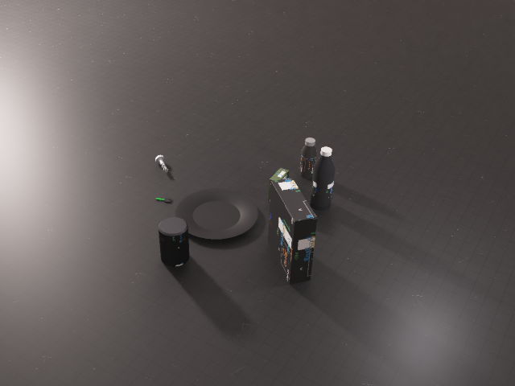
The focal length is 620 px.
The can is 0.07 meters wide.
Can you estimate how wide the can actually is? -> 0.07 meters
